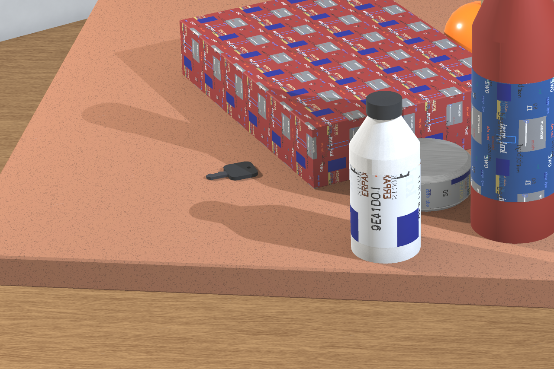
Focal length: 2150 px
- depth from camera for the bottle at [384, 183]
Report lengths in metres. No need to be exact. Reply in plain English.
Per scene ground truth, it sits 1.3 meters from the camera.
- In camera coordinates, the bottle at [384, 183] has a depth of 1.3 meters.
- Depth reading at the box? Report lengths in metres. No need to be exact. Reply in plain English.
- The scene depth at the box is 1.5 meters.
